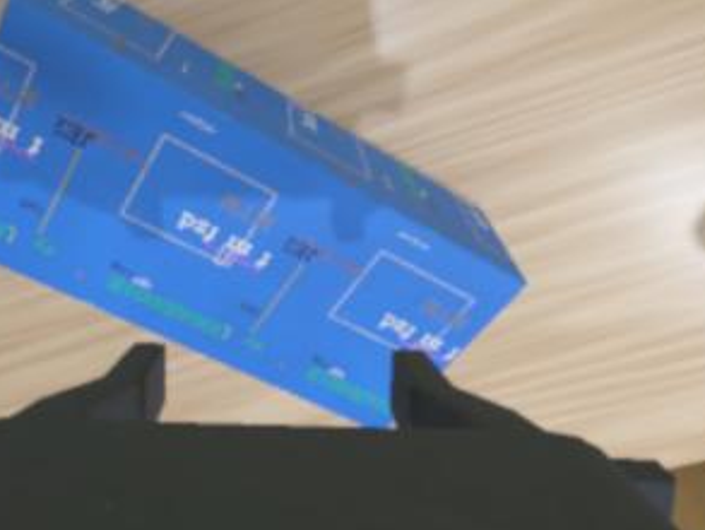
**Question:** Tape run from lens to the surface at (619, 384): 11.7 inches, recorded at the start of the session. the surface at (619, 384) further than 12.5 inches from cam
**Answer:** No.

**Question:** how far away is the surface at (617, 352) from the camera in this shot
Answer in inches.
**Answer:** Roughly 11.2 inches.

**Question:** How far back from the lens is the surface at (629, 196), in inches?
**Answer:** Roughly 9.4 inches.

